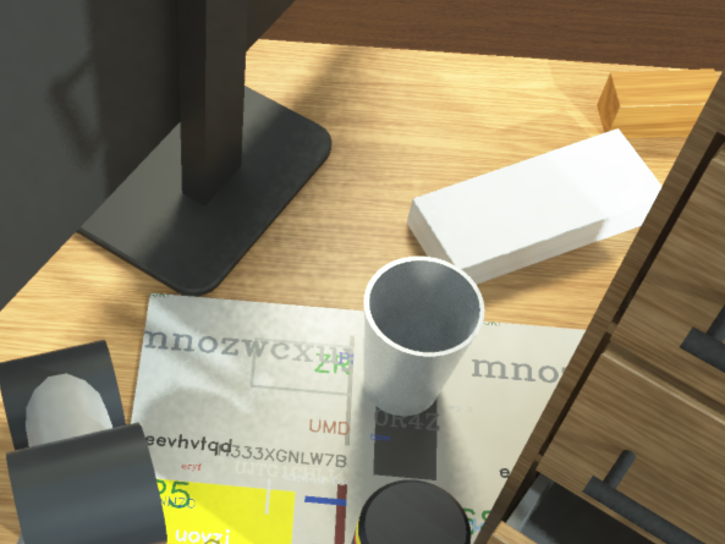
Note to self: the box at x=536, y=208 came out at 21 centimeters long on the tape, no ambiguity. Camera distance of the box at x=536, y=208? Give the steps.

True size ~ 21.0 cm (as stated)
Edge pixels: (424, 248), (650, 170)
Size in pixels = sqrt((650 - 424)**2 + (248 - 170)**2) = 239 px
Focal length ~ 1180 px
Depth = focal length * true size / size in pixels = 1180 * 21.0 / 239 = 103.7 cm
